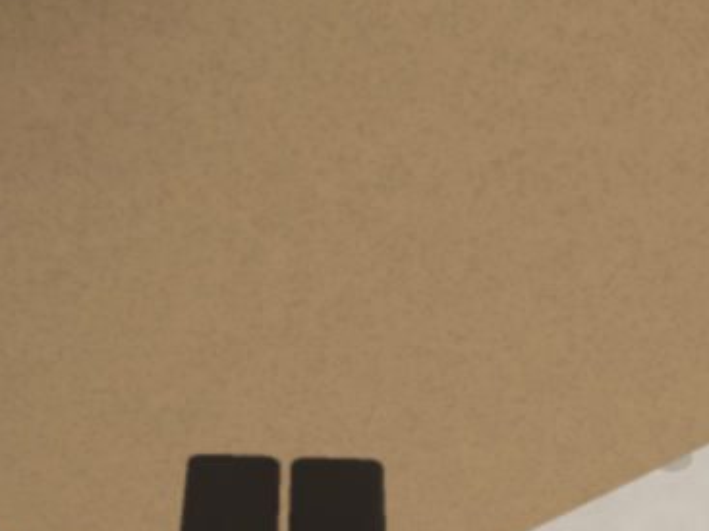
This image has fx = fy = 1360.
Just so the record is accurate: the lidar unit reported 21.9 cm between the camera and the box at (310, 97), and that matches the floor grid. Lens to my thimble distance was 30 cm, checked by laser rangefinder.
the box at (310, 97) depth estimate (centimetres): 21.9
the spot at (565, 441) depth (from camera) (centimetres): 27.4
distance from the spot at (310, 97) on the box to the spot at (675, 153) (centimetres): 6.2
